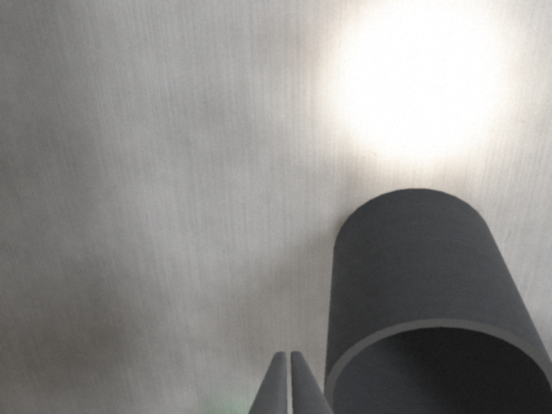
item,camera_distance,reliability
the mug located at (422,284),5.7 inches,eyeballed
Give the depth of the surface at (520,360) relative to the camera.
Close to 7.1 inches.
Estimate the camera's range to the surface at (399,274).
Maybe 6.5 inches.
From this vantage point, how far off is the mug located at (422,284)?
Its depth is about 6.1 inches.
